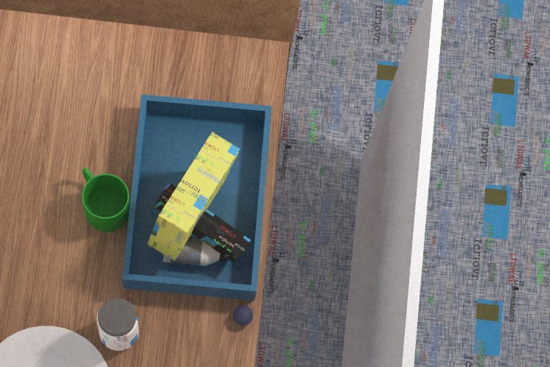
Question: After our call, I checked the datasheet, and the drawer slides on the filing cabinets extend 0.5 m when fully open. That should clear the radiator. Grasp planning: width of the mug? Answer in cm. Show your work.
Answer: Distance: about 299.4 cm
Edge pixels: (82, 199), (129, 199)
Apparent size = 129 - 82 = 47 px
Focal length: about 1500 px
Real size = distance * apparent size / focal length = 299.4 * 47 / 1500 = 9.4 cm
